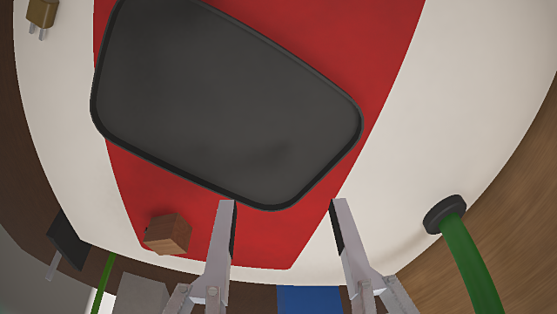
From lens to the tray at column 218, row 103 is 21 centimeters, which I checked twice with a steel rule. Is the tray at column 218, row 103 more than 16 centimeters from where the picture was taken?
Yes
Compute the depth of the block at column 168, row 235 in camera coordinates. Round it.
~28 centimeters
